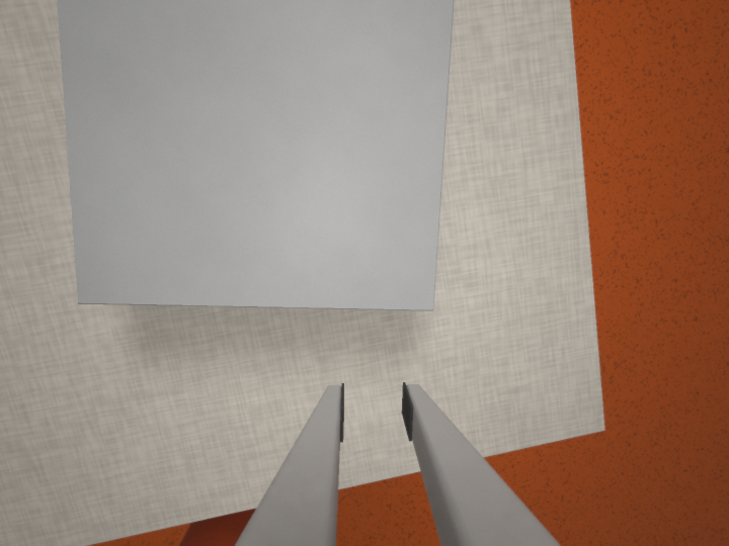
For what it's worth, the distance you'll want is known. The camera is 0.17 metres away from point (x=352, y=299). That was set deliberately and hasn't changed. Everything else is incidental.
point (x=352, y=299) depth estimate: 0.17 metres
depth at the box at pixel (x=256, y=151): 0.16 metres
